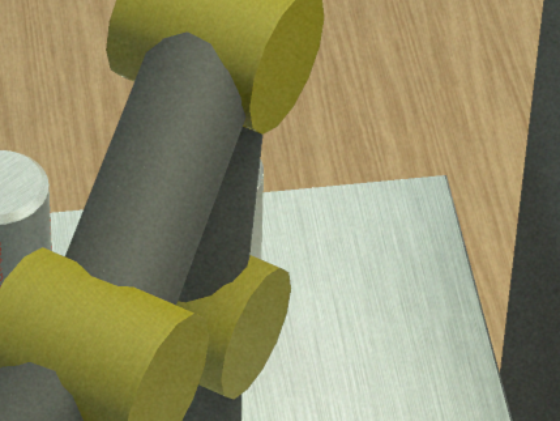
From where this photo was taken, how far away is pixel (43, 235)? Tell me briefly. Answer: Around 188 centimeters.
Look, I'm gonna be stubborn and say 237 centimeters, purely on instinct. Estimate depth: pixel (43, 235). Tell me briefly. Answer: Somewhere near 188 centimeters.
